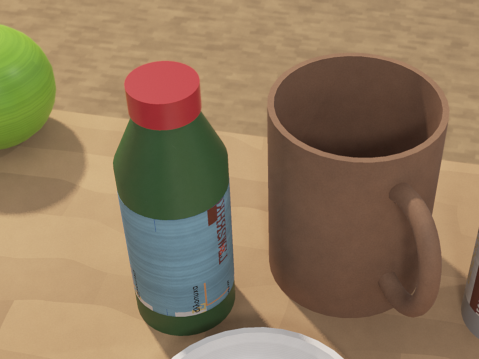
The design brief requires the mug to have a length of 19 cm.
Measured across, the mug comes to 7.9 cm.
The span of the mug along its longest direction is 13.1 cm.
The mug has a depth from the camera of 36.3 cm.
